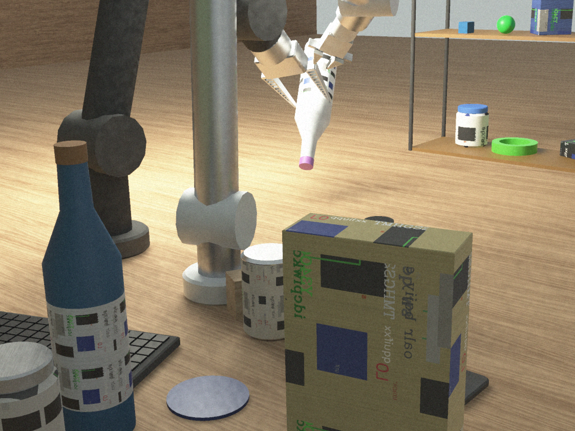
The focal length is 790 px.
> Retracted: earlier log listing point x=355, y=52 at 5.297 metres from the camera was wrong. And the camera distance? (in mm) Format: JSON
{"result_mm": 4679}
